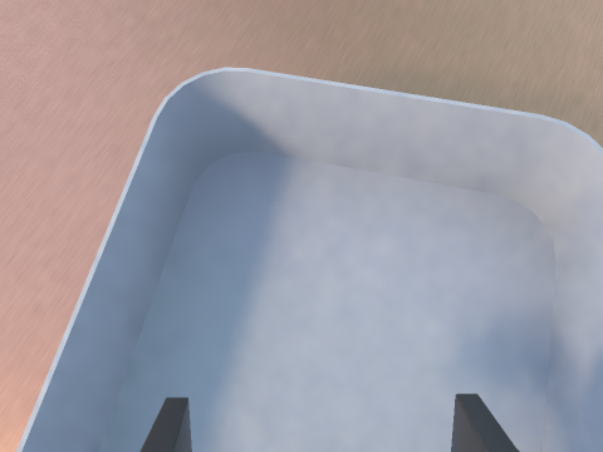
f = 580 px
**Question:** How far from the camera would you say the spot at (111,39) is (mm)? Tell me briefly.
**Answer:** I'd say 389 millimeters.

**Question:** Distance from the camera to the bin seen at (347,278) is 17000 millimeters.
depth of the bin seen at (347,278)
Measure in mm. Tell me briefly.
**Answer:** 17000 millimeters can't be right. It looks like about 308 millimeters.

